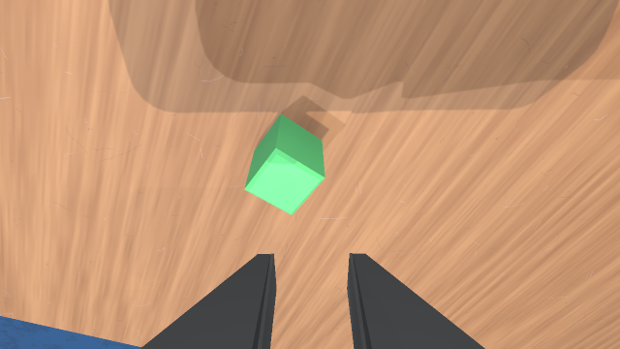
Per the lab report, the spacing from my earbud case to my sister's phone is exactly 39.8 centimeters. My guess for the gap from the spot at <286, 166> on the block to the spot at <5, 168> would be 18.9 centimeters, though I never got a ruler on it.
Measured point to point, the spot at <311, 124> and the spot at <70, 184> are 12.5 centimeters apart.
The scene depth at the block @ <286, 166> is 12.8 centimeters.
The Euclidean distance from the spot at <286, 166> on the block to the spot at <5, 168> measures 14.4 centimeters.
